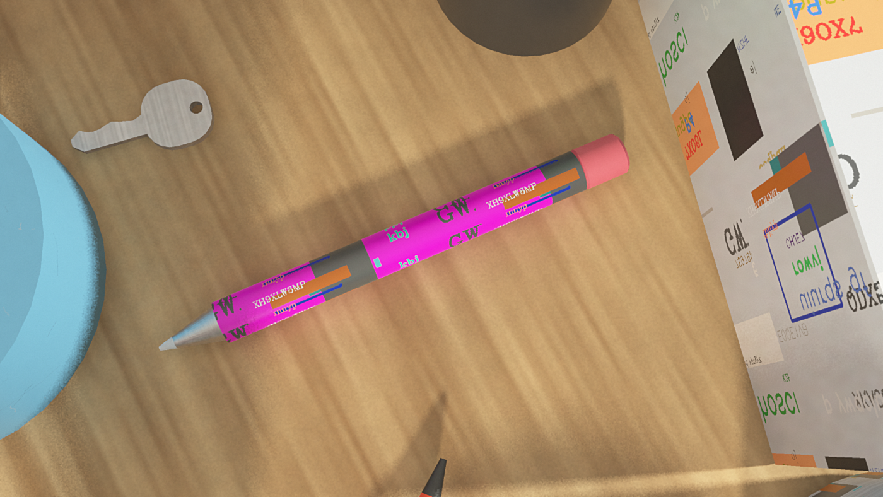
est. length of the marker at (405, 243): 14.6cm
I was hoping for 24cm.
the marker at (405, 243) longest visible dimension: 14.6cm
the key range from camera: 28.5cm
